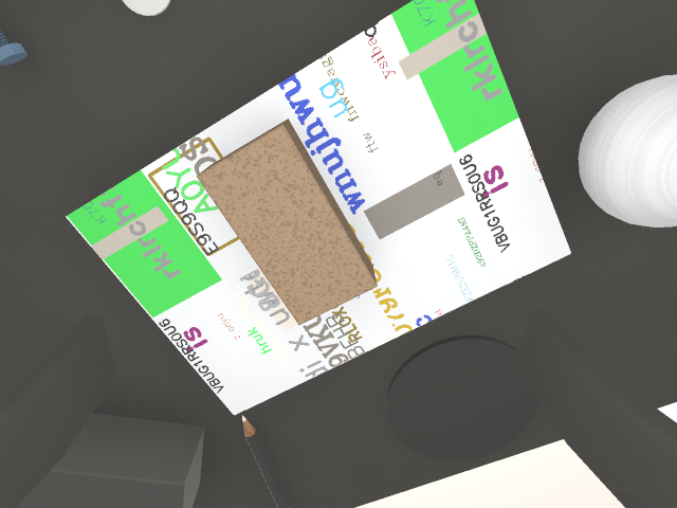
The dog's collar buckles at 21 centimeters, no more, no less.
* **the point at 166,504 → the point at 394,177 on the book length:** 22 centimeters
